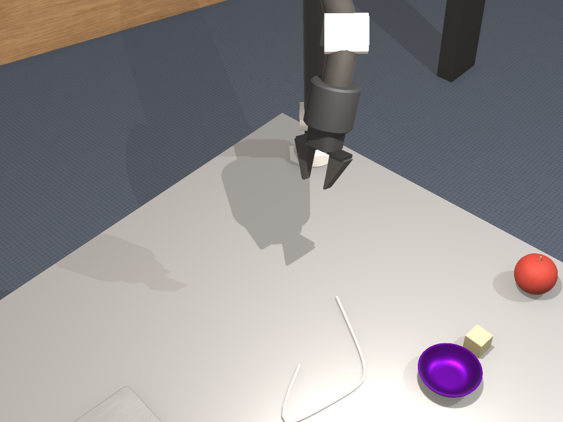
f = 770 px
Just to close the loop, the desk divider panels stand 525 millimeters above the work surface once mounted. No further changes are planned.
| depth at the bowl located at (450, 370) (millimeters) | 1182 |
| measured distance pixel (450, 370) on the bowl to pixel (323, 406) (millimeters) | 206 |
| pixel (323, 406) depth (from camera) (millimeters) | 1141 |
